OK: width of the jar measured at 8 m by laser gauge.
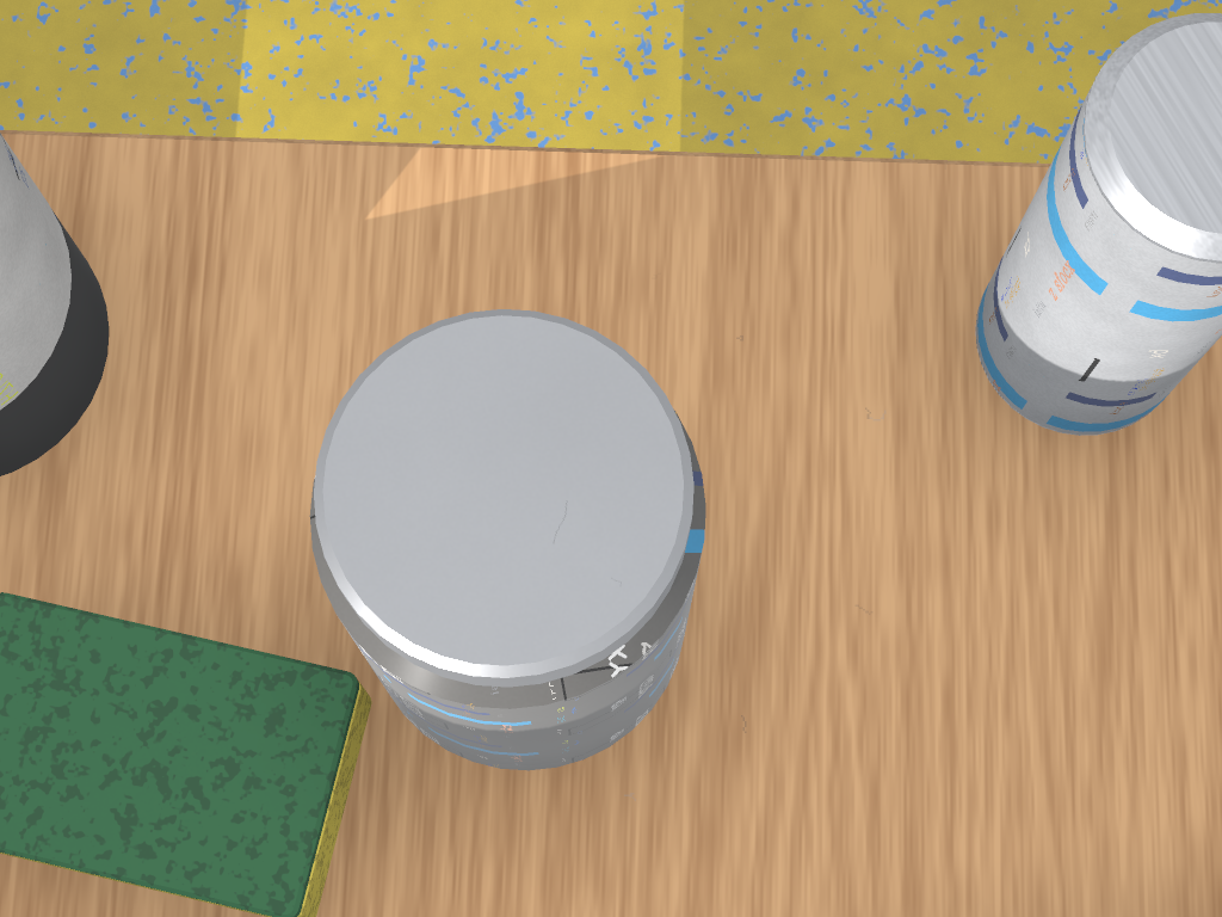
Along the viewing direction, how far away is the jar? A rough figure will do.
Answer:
39 centimetres
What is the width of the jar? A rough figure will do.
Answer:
8 m can't be right. It looks like about 8 centimetres.
